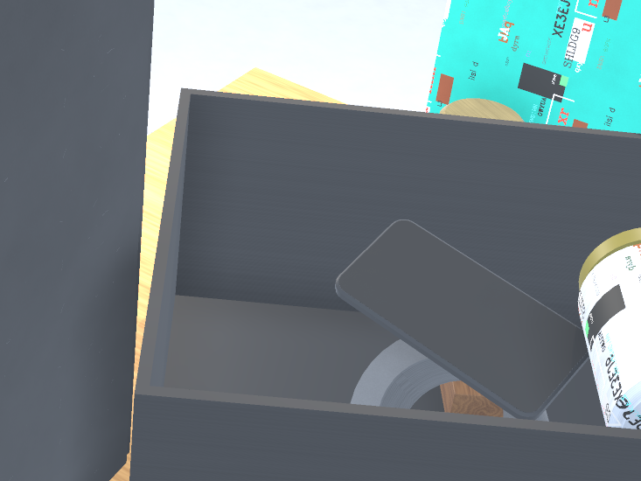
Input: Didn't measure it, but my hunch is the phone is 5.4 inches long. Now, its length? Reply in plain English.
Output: The true length of the phone, not its pixel size, is 5.8 inches.
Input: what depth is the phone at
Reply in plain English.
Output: The phone has a depth from the camera of 31.4 inches.
